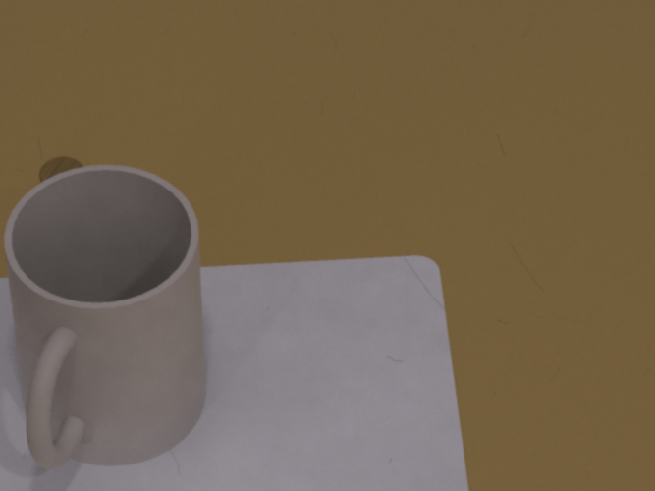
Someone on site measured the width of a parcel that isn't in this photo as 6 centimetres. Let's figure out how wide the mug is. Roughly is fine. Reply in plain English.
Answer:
About 8 centimetres across.
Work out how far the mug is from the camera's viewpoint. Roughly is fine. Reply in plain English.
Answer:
The depth is 115 centimetres.
